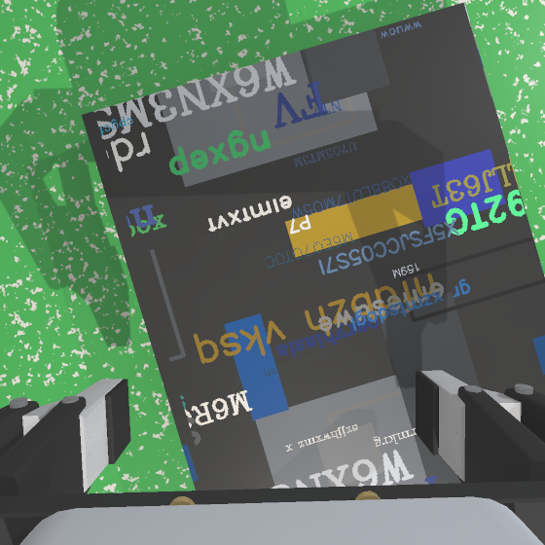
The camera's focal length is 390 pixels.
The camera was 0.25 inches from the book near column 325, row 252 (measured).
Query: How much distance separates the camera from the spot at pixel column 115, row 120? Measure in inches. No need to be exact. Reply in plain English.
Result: I'd estimate 6 inches.
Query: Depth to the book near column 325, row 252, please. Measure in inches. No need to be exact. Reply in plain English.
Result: It looks closer to 6 inches, so I'd double-check that 0.25 inches.
